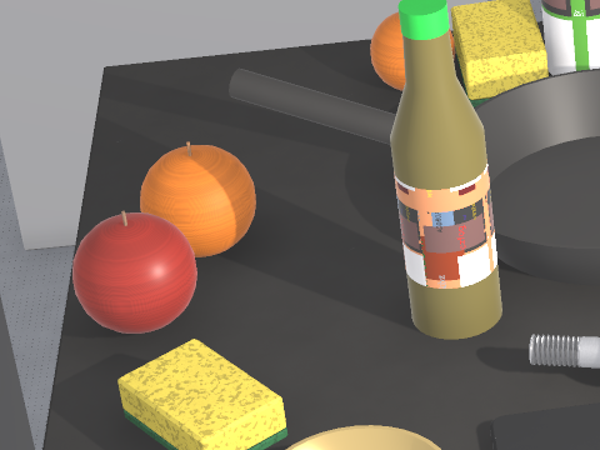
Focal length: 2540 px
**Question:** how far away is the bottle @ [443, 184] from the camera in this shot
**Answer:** 1.59 meters

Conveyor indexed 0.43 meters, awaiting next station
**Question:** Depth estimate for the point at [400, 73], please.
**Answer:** 1.91 meters

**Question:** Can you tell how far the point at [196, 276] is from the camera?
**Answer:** 1.7 meters

